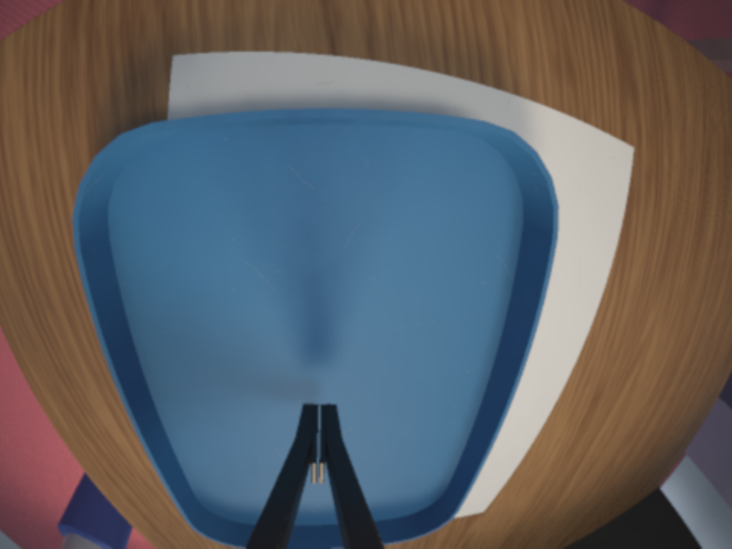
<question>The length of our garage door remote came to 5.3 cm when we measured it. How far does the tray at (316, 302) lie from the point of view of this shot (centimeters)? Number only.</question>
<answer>14.4</answer>
